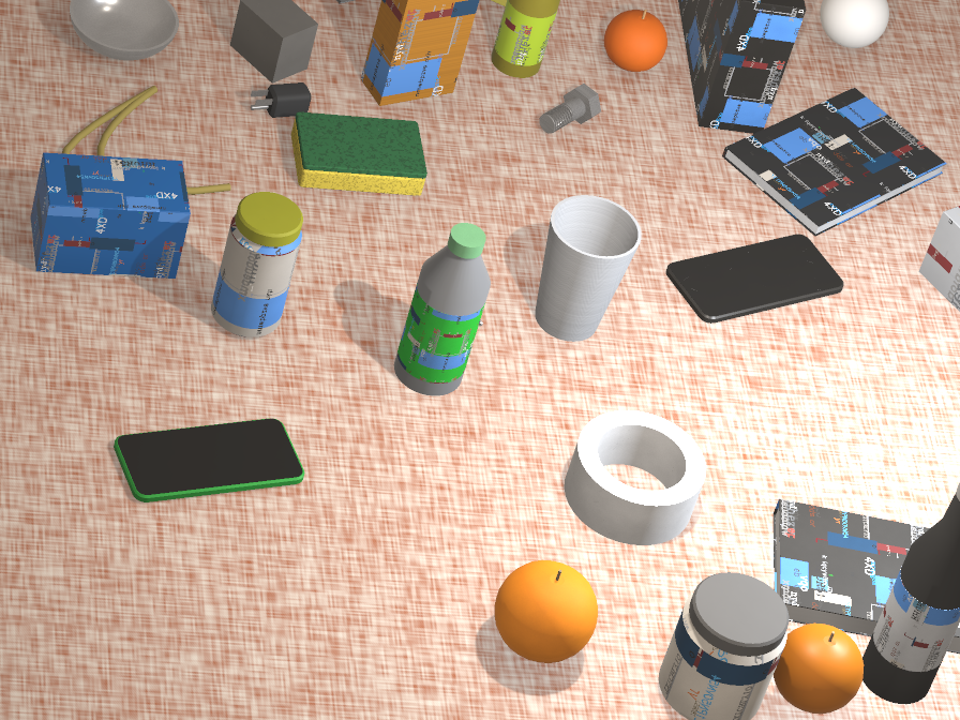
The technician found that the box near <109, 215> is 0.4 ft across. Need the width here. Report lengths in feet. 0.4 ft.
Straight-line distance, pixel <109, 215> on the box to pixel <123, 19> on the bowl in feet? 1 ft.
